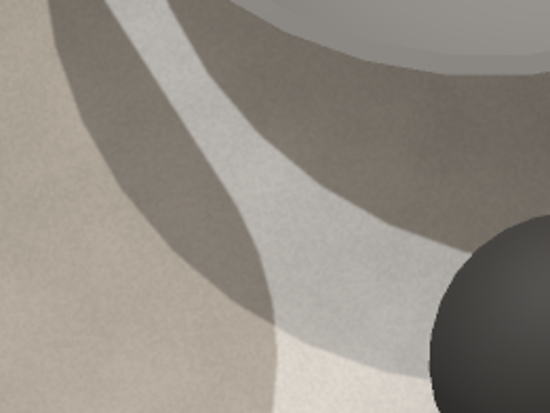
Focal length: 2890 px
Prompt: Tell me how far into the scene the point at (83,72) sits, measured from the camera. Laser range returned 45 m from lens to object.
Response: It looks closer to 45 cm, so I'd double-check that 45 m.

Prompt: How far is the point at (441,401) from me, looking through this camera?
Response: approximately 41.4 cm

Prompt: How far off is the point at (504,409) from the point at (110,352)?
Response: approximately 7 cm

